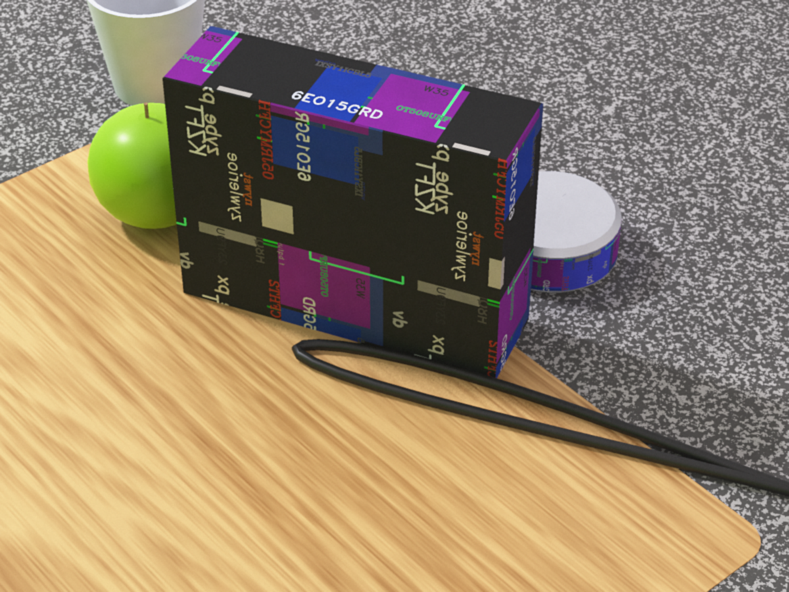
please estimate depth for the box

98.2 cm.

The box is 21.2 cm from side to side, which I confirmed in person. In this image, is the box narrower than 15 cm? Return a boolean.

False

